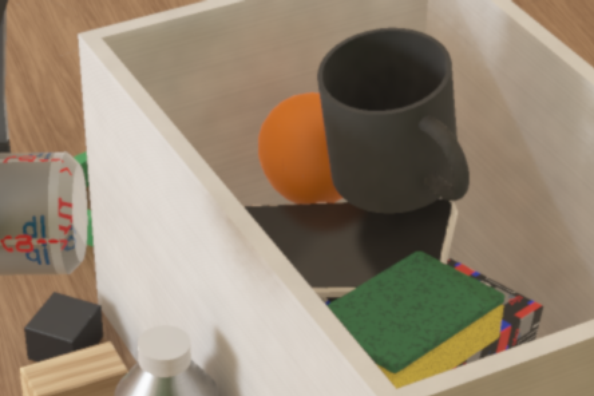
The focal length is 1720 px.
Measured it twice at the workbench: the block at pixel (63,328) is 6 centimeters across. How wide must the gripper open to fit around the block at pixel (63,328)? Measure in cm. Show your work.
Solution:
Real size = 6.0 cm (your figure)
Answer: 6.0 cm
